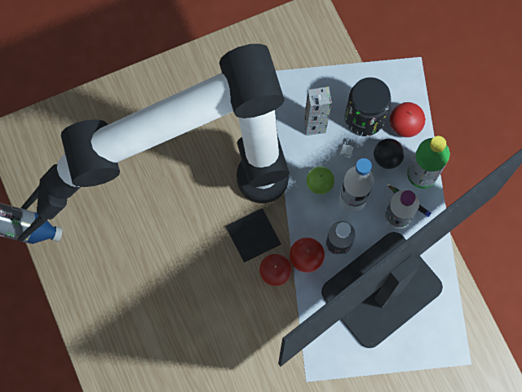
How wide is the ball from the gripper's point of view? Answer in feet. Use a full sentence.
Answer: The true width of the ball is 0.2 feet.
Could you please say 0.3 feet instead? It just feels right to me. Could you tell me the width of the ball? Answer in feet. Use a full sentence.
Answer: The physical width of the ball comes out to 0.2 feet.
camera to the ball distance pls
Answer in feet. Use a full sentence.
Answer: The ball has a depth from the camera of 6.9 feet.
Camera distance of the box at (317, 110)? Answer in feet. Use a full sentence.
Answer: The range from the camera to the box at (317, 110) is 6.7 feet.
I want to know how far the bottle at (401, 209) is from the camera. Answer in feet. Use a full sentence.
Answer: In camera coordinates, the bottle at (401, 209) has a depth of 6.7 feet.
